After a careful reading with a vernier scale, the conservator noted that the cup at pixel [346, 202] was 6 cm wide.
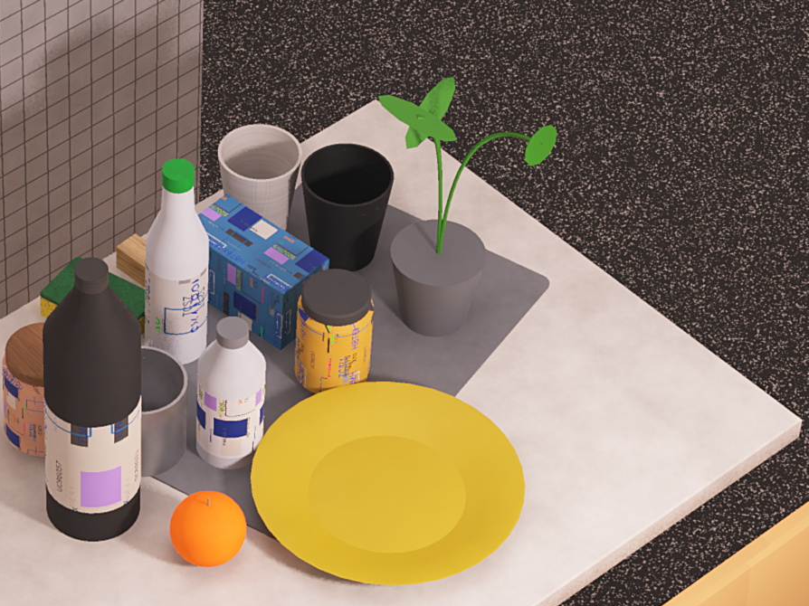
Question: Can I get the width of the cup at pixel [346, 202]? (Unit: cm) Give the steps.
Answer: True span = 6.0 cm, as given
So the width is 6.0 cm.
